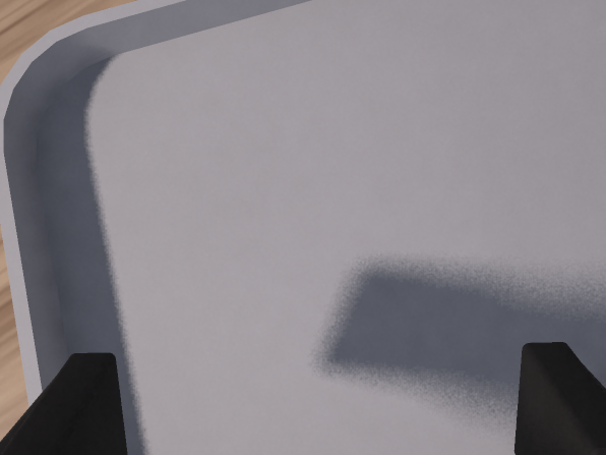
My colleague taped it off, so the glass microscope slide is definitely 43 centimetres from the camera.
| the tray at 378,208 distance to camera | 18.4 centimetres |
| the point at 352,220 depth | 18.5 centimetres |
